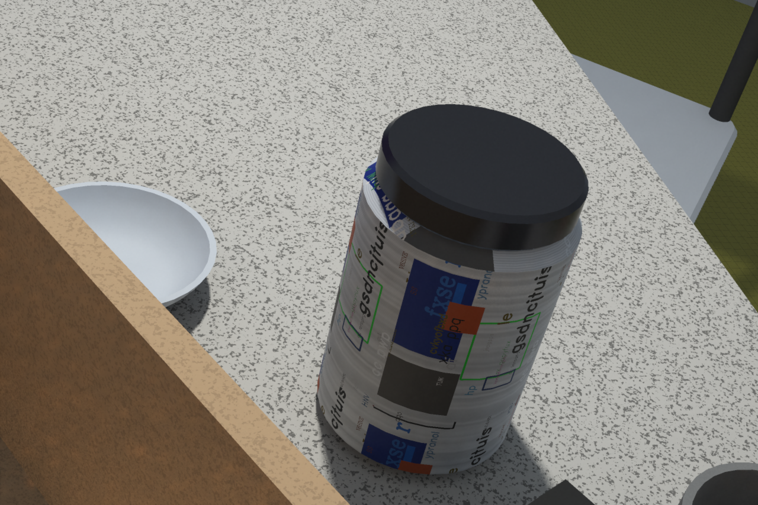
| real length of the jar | 5.7 inches |
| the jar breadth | 3.1 inches |
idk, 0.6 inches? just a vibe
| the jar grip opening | 3.1 inches |
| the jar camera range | 14.6 inches |
